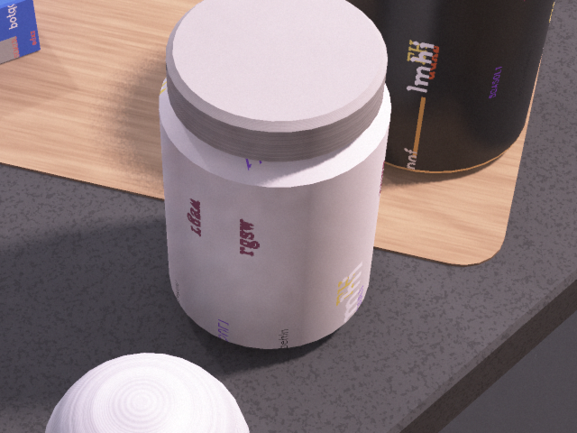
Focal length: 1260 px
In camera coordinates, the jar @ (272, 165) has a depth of 33 centimetres.
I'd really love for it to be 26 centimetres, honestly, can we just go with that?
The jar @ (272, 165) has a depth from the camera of 33 centimetres.
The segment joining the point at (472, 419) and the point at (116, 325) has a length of 103 centimetres.
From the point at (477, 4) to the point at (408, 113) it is 5 centimetres.
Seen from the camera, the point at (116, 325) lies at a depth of 40 centimetres.
